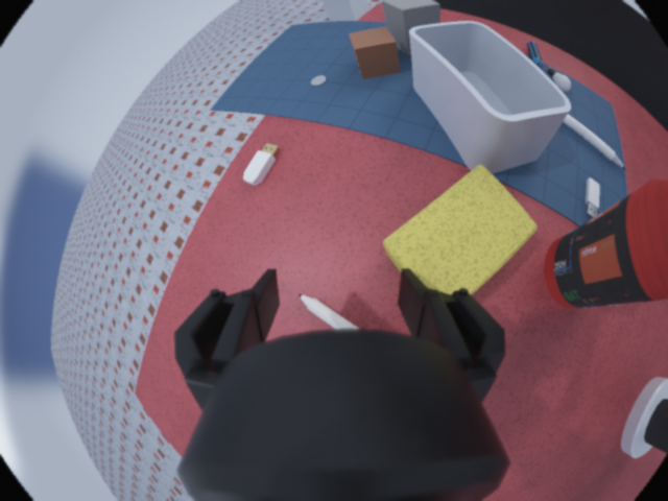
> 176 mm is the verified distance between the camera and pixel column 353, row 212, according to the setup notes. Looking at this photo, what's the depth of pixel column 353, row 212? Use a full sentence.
Pixel column 353, row 212 has a depth from the camera of 176 mm.
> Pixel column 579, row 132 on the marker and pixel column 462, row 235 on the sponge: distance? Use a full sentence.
Measured point to point, pixel column 579, row 132 on the marker and pixel column 462, row 235 on the sponge are 193 mm apart.
